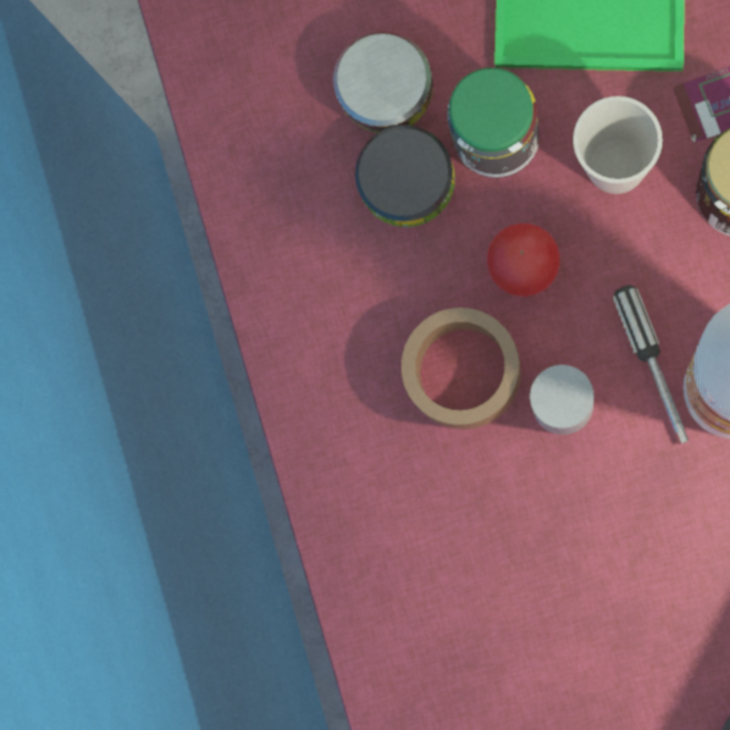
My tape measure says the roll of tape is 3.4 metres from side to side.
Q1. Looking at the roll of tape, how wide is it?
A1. I think there's been a mix-up: it looks like 0.1 metres, not 3.4 metres.

